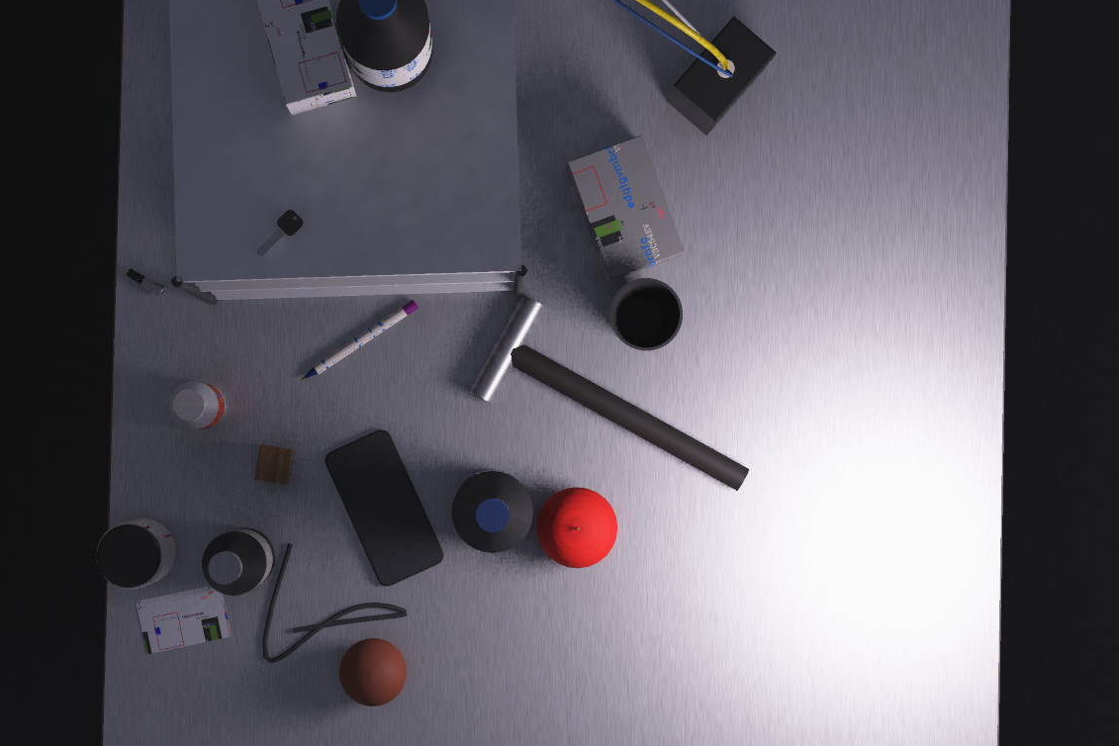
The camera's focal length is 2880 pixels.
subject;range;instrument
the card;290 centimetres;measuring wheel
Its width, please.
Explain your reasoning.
Depth ≈ 290.0 cm (your figure)
Edge pixels: (178, 593), (189, 644)
Span in the image = √((189 − 178)² + (644 − 593)²) = 52 px
True span = depth × span in the image / focal length = 290.0 × 52 / 2880 = 5.2 cm
